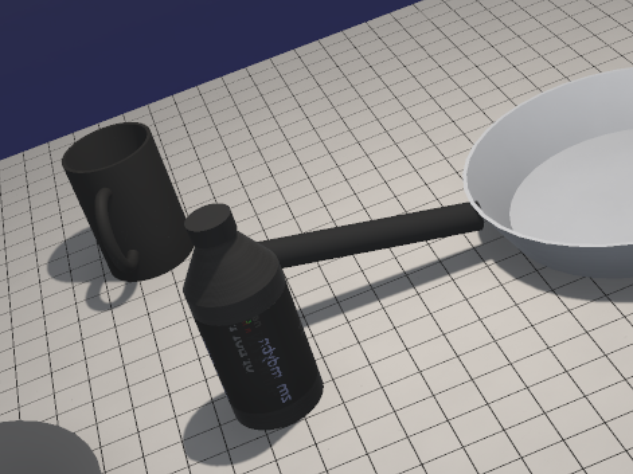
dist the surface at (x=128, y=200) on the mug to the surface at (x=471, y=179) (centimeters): 26.7
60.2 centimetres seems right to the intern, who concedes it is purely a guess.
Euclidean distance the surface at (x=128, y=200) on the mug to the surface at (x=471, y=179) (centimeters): 26.7
